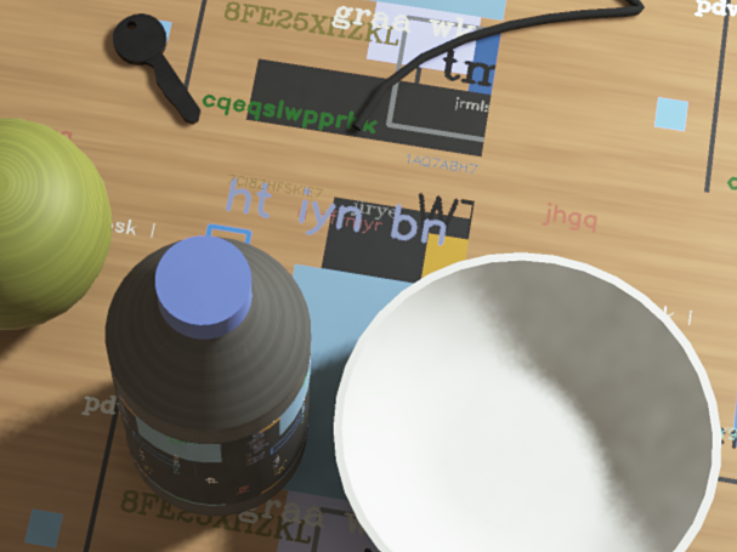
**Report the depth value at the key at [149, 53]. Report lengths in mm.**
That's 848mm.

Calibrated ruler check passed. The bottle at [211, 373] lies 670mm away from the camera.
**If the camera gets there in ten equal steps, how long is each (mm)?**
It works out to 67mm.

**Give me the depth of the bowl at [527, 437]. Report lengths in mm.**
794mm from the camera.

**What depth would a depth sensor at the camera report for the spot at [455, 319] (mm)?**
Depth: 795mm.

